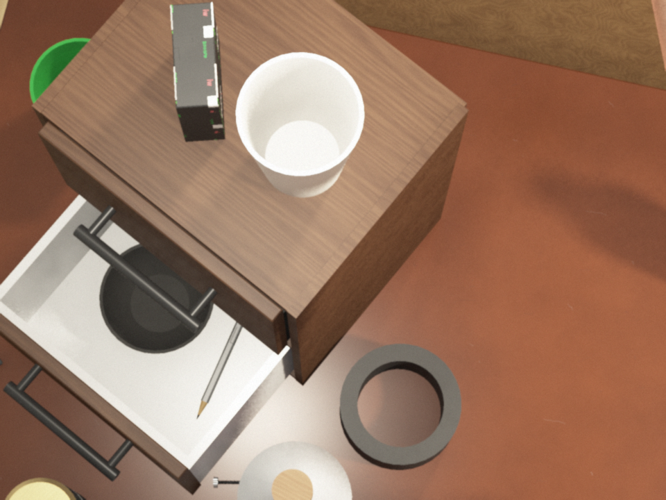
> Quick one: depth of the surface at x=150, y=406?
1.61 m
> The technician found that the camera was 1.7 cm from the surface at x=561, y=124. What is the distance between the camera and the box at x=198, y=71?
1.24 m
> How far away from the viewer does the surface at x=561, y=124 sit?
Roughly 1.68 m. The 1.7 cm figure must have the wrong number or unit.
